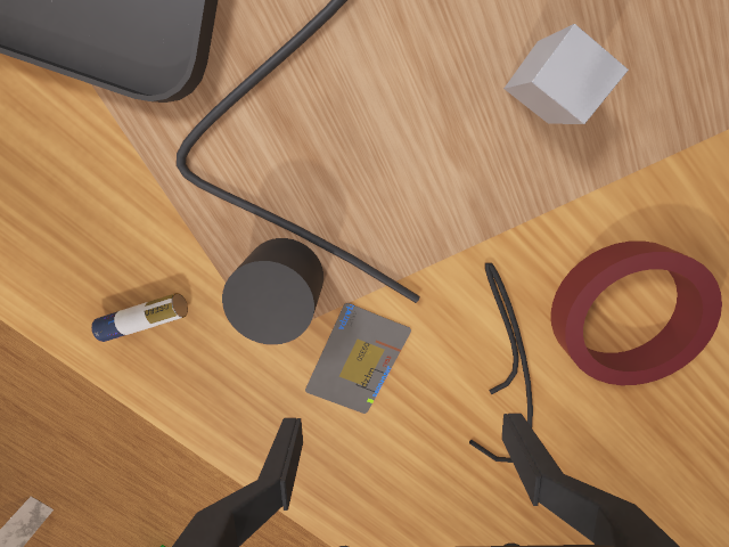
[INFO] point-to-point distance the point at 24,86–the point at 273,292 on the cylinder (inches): 7.8
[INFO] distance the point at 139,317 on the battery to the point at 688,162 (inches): 14.8
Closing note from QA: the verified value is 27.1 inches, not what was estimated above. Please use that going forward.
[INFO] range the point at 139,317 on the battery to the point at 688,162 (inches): 27.1
